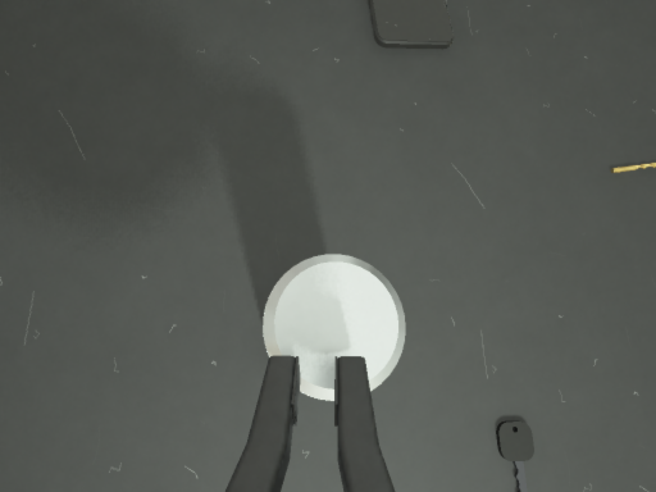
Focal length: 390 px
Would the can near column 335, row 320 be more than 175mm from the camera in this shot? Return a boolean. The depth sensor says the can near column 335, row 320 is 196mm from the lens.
true
